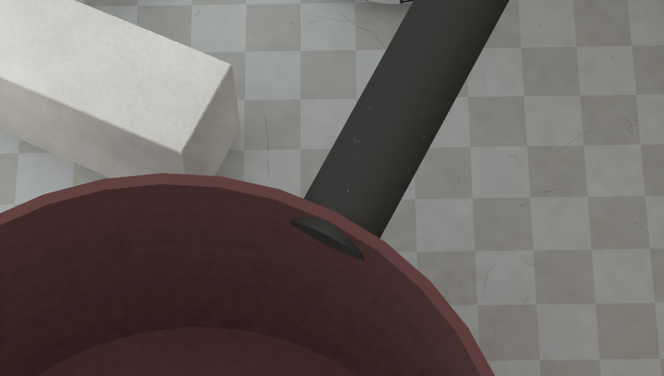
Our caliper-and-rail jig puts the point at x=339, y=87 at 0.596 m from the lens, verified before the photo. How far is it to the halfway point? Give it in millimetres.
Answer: 298 millimetres.
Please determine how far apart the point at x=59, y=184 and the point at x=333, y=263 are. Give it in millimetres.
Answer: 131 millimetres.
